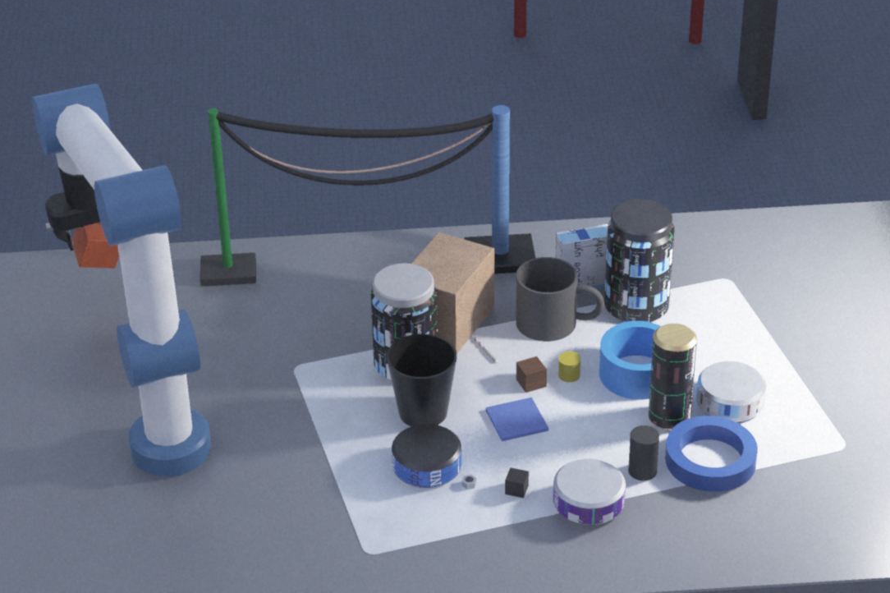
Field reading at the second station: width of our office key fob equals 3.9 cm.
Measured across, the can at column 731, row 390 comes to 8 cm.
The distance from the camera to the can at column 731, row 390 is 253 cm.
